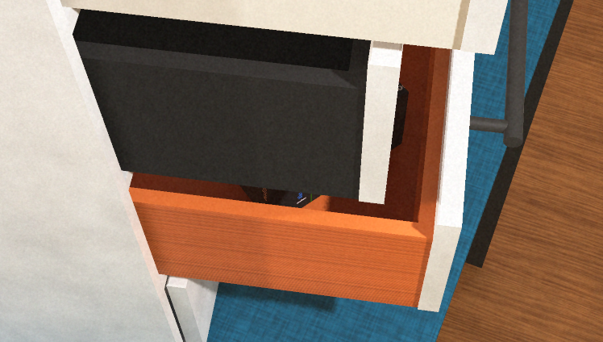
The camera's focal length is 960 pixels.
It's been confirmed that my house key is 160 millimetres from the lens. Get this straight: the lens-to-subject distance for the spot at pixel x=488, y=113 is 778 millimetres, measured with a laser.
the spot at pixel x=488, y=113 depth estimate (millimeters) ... 778
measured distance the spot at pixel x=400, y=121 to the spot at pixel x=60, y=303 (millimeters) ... 237
